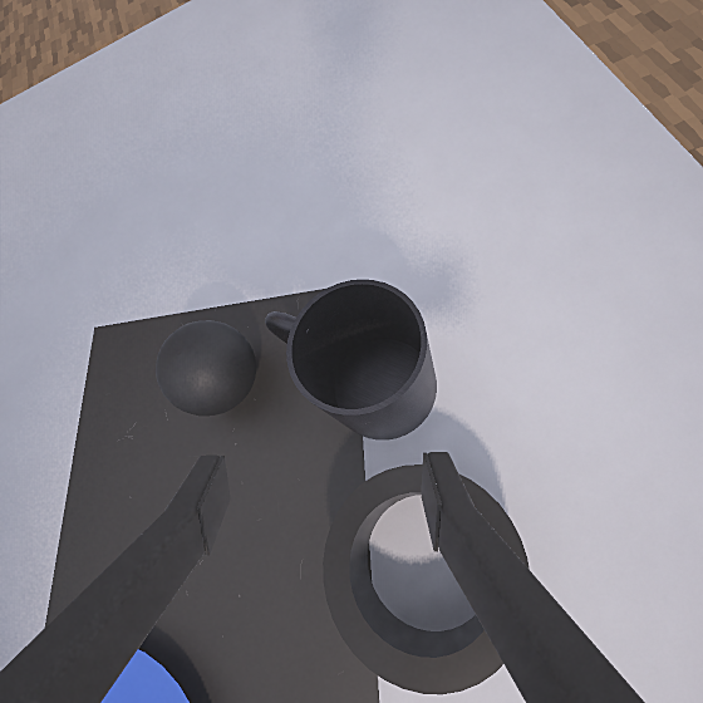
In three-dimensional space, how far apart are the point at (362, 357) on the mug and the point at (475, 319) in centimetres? 8.5
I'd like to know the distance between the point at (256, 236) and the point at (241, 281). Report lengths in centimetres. 4.5
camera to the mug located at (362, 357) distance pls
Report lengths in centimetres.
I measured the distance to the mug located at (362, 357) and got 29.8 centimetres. 29.8
